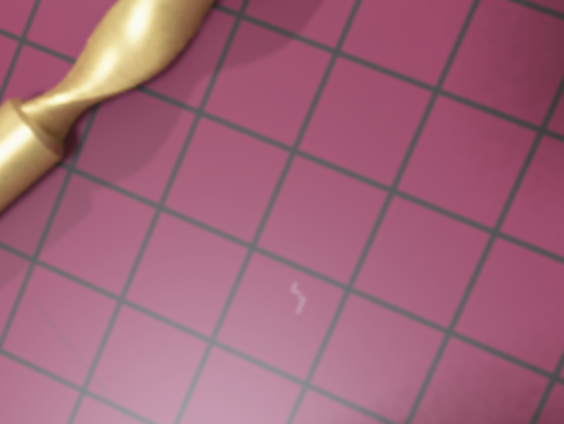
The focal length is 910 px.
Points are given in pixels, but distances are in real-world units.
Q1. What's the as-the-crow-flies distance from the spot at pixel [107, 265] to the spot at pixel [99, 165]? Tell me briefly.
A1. approx 0.013 m

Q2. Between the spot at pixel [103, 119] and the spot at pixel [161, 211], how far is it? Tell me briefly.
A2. ~0.014 m

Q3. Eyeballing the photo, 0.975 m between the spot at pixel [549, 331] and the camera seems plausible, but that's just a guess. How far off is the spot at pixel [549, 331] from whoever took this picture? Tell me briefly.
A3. Approximately 0.11 m.

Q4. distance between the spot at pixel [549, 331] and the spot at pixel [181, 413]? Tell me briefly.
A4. About 0.046 m.

